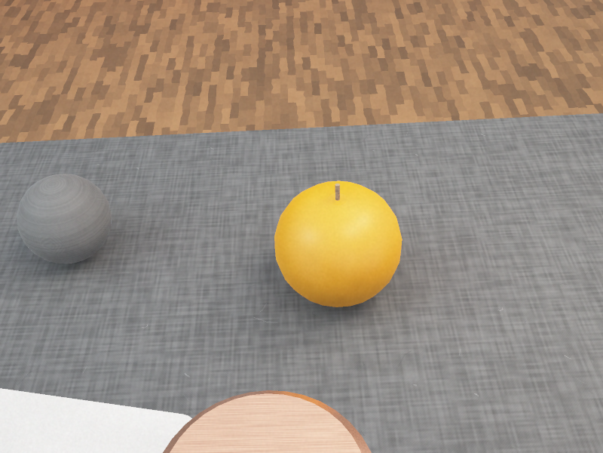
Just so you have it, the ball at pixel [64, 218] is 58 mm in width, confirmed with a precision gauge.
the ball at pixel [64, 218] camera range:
437 mm
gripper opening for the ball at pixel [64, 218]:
58 mm
